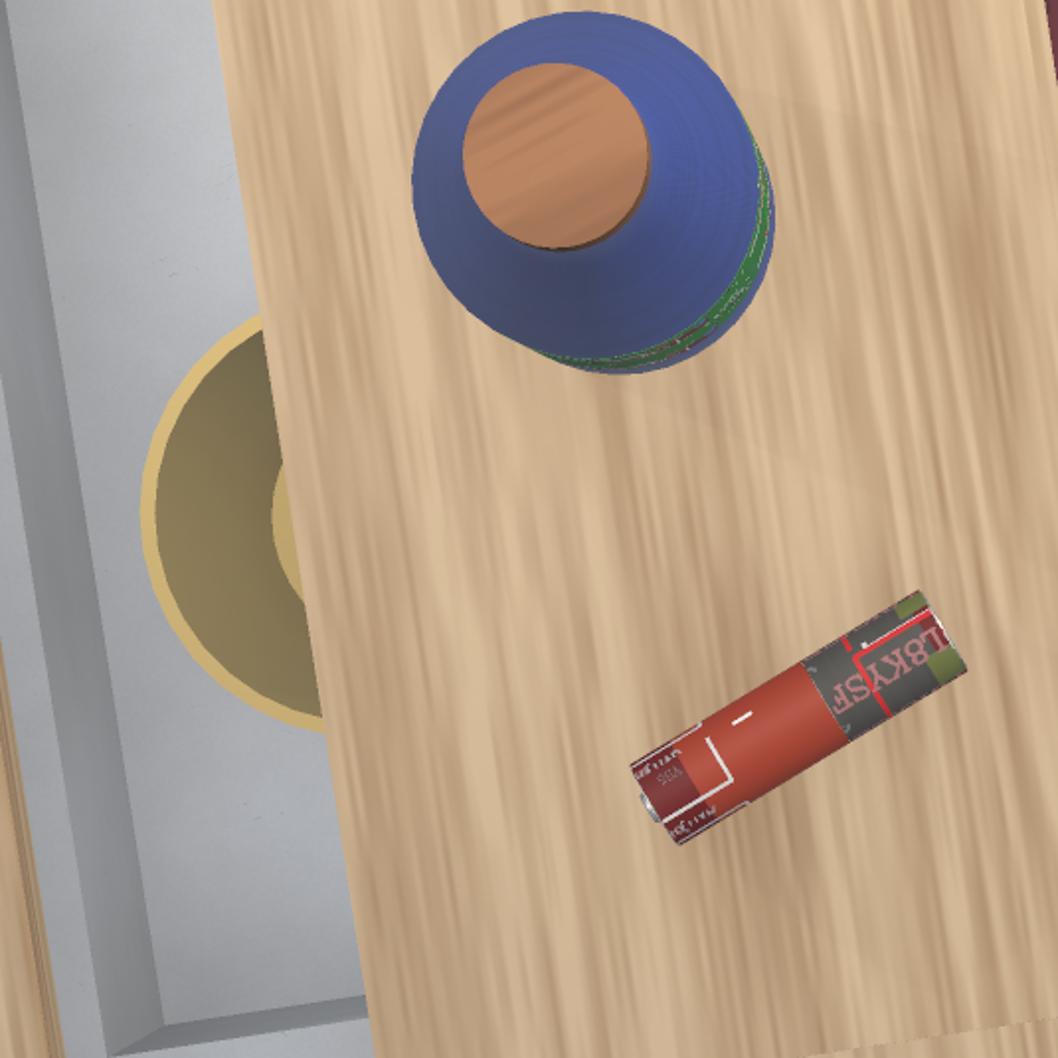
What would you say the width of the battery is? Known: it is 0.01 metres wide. 0.01 metres
